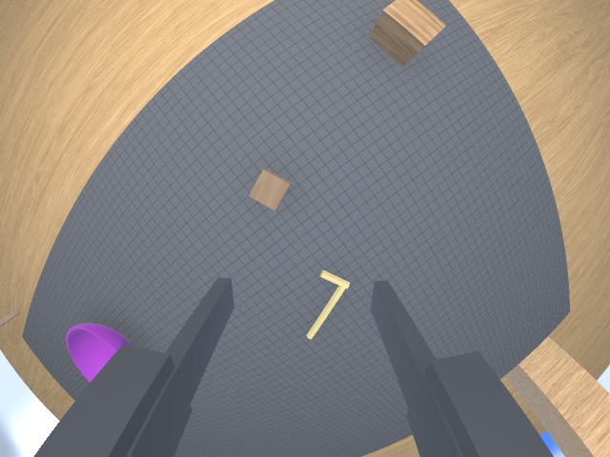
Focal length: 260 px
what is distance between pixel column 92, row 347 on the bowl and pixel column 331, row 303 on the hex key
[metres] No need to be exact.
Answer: 0.36 meters
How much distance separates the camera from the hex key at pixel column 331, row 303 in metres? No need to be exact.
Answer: 0.25 meters
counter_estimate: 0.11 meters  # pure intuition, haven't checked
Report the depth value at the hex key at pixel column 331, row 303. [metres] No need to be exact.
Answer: 0.25 meters
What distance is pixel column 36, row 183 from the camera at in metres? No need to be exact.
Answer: 0.9 meters
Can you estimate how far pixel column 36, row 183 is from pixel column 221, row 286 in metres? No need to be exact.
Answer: 1.75 meters
